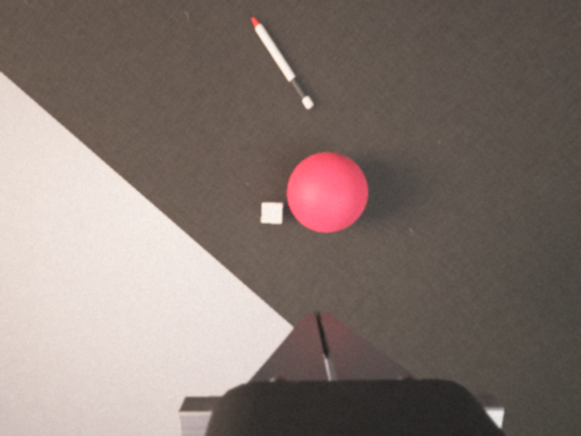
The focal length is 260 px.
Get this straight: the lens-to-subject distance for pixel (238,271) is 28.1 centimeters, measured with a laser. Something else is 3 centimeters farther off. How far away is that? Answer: 31.1 centimeters
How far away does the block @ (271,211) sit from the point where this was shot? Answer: 25.1 centimeters
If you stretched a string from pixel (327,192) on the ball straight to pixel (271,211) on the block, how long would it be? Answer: 7.3 centimeters
